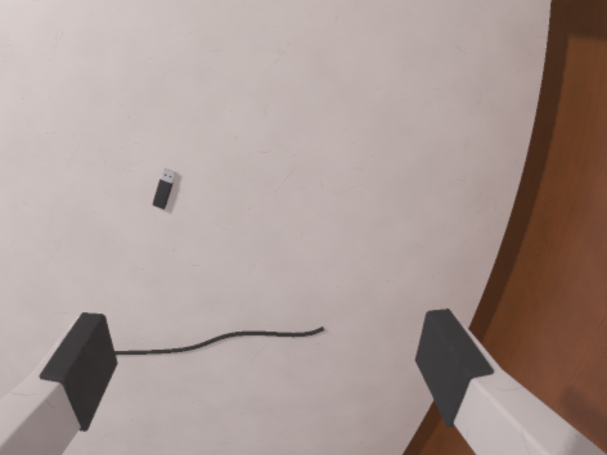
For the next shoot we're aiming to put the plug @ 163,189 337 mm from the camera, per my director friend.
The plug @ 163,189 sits 370 mm from the camera.
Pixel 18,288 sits 394 mm from the camera.
